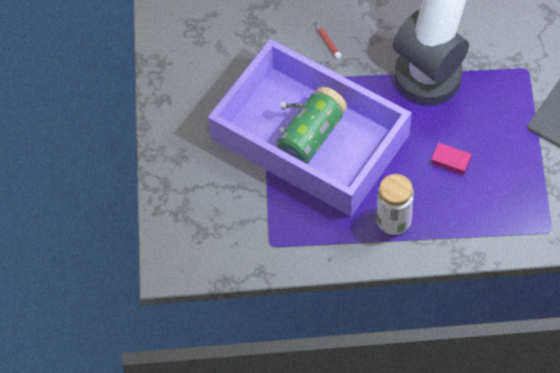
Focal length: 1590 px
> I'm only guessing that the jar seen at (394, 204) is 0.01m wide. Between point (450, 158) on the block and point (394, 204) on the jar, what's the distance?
~0.2m
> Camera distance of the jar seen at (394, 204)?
~2.69m
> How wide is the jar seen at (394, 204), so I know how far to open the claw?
~0.06m
